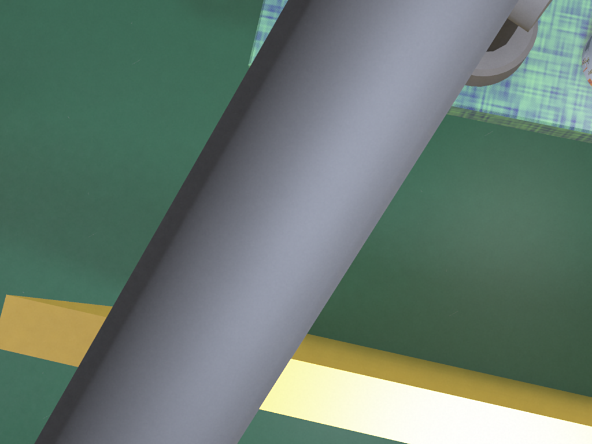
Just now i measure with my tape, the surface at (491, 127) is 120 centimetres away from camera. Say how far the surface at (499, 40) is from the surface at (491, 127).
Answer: The distance from the surface at (499, 40) to the surface at (491, 127) is 68.4 centimetres.
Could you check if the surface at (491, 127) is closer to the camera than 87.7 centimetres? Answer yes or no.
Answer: No.
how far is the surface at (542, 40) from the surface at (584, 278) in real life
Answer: Measured in 3D, the distance from the surface at (584, 278) to the surface at (542, 40) is 65.9 centimetres.
